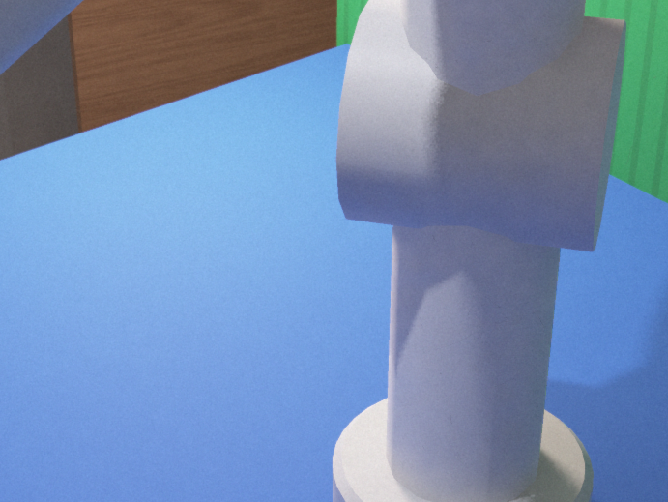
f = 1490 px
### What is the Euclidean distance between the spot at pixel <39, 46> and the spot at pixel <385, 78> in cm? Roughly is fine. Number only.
201

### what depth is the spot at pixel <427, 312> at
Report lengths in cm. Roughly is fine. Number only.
58

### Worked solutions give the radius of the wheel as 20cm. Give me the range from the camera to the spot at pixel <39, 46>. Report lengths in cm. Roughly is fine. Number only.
246

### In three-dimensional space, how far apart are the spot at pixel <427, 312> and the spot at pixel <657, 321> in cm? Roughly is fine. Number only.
26

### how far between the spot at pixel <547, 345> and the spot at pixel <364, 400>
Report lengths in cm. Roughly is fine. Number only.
16

